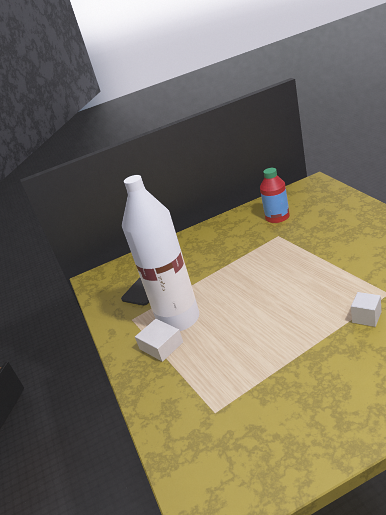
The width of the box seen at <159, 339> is 70mm.
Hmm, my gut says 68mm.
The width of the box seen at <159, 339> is 70mm.
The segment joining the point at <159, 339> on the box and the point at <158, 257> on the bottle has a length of 155mm.
